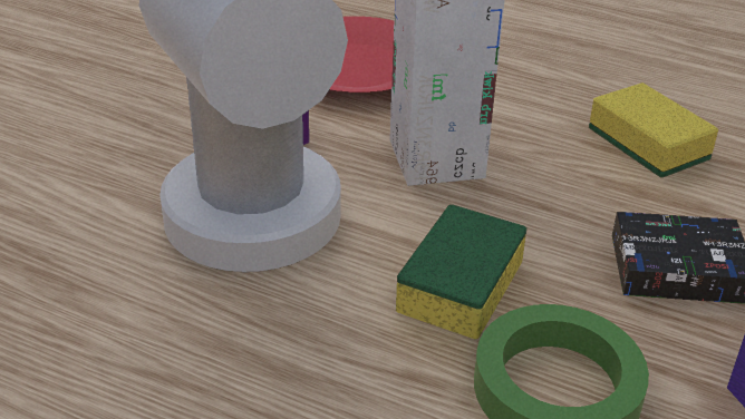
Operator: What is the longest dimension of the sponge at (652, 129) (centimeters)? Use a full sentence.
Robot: Along its longest axis, the sponge at (652, 129) measures 10.8 cm.
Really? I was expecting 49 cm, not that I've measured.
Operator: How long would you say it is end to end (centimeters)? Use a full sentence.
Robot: The longest visible dimension of the sponge at (652, 129) is 10.8 cm.
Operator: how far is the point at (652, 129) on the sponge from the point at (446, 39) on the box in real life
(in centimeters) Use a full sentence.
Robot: Going straight from the point at (446, 39) on the box to the point at (652, 129) on the sponge covers 21.9 cm.
